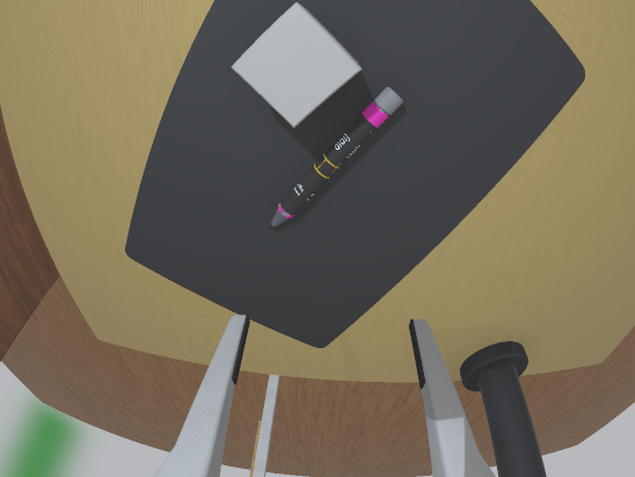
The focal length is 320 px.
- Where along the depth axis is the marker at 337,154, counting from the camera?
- 7.8 inches
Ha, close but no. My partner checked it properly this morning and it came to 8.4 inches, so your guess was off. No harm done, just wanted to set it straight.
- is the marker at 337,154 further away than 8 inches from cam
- yep
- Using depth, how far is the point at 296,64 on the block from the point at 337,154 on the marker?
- 3 inches
